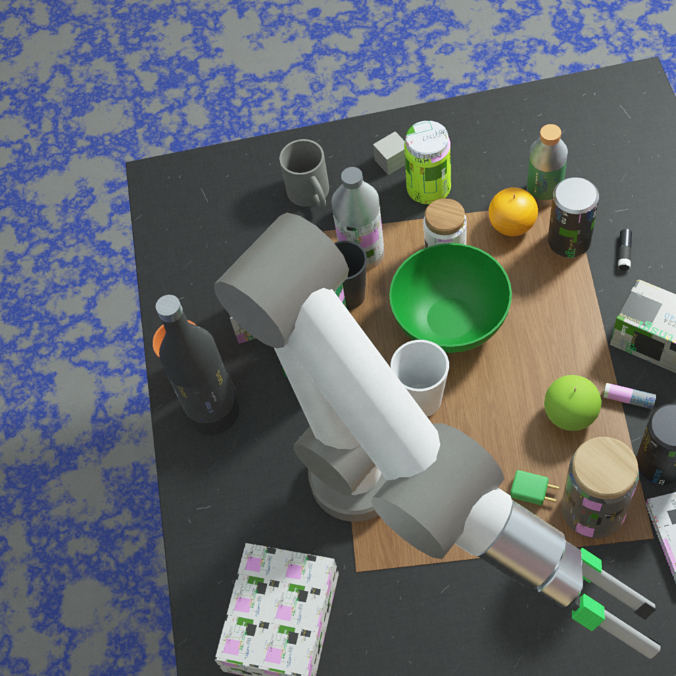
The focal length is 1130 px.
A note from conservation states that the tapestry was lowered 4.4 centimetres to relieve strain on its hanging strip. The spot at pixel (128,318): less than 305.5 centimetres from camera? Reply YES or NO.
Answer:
YES
